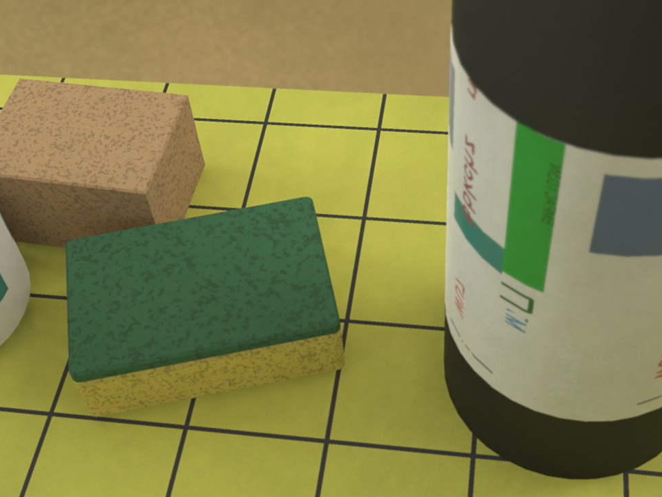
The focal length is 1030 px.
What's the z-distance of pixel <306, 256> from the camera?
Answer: about 370 millimetres
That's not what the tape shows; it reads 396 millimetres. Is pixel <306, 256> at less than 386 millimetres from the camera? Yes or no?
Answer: no
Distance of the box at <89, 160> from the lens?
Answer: about 419 millimetres
